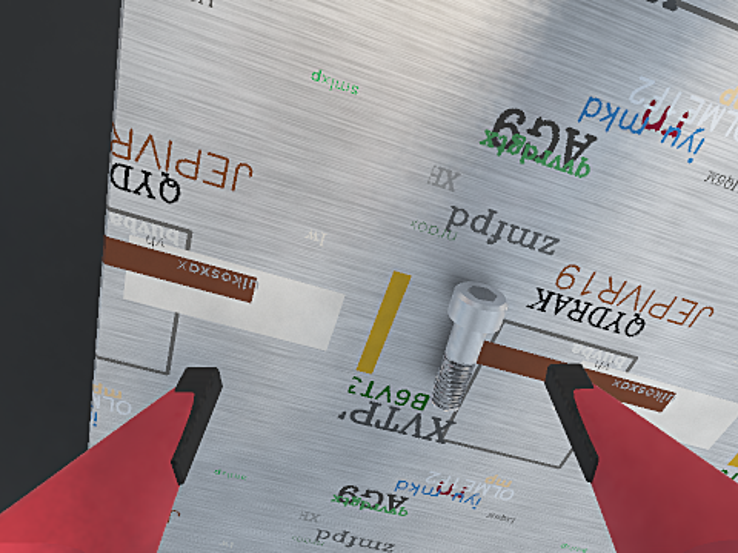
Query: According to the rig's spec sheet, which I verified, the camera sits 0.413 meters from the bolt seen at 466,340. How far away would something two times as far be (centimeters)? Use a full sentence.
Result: It works out to 82.6 cm.
